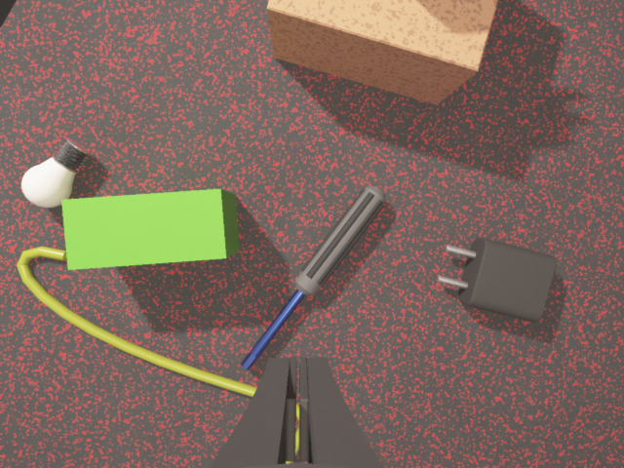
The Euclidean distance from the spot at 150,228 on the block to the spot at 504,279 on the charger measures 20 centimeters.
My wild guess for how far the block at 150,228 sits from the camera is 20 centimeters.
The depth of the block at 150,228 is 21 centimeters.
